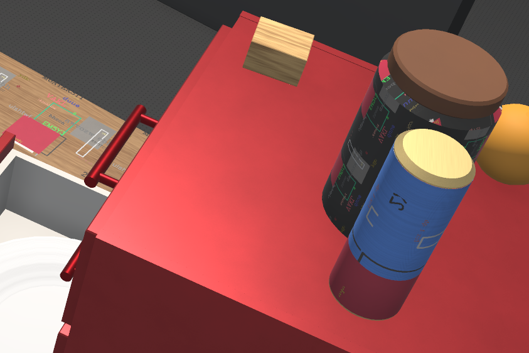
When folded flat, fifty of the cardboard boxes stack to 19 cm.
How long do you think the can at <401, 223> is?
13.8 cm
